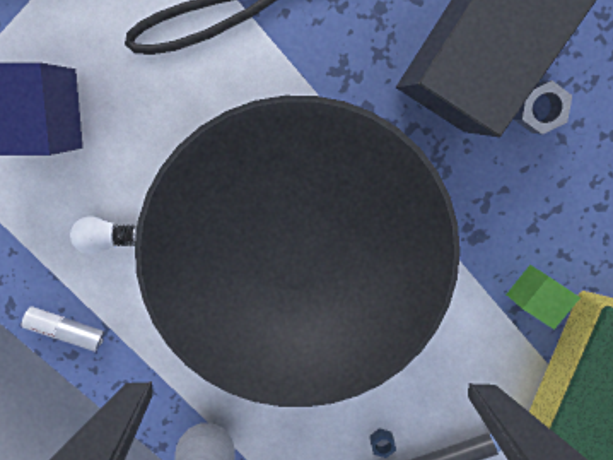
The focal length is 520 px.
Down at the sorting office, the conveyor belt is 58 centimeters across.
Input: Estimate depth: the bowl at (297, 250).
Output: About 32.8 centimeters.
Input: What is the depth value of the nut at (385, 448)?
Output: About 36.4 centimeters.
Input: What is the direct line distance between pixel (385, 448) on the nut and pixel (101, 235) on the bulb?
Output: About 24 centimeters.
